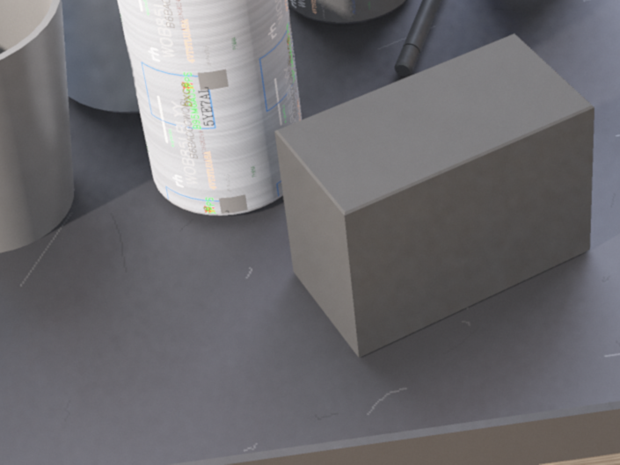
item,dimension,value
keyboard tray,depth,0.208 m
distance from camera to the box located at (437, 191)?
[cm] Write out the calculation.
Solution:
Actual size ≈ 12.7 cm
Endpoints: (291, 254), (593, 132)
Size in pixels = √((593 - 291)² + (254 - 132)²) = 326 px
Focal length ≈ 1650 px
Distance from the camera = focal length × actual size / size in pixels = 1650 × 12.7 / 326 = 64.3 cm
